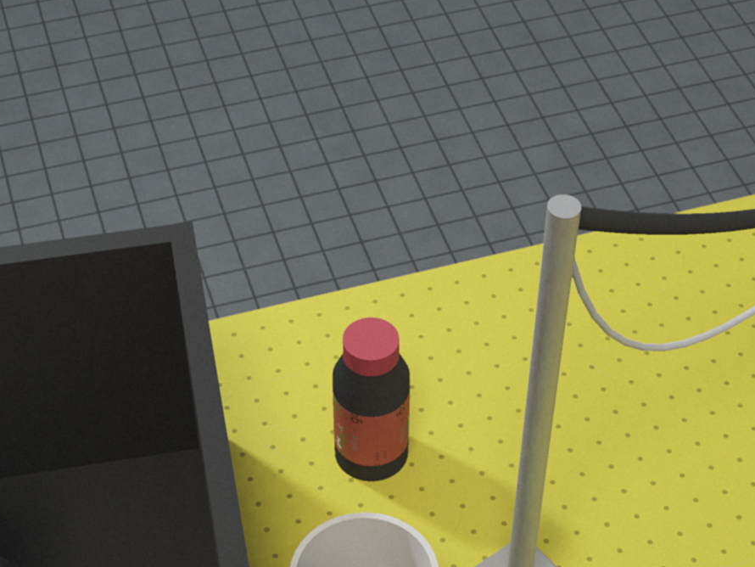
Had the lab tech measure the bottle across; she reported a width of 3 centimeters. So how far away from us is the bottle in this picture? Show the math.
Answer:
Physical size = 3.0 cm (given)
Edge pixels: (332, 399), (409, 399)
Size in the image = 409 - 332 = 77 px
Focal length ≈ 1610 px
Distance from the camera = focal length · physical size / size in the image = 1610 · 3.0 / 77 = 62.7 cm
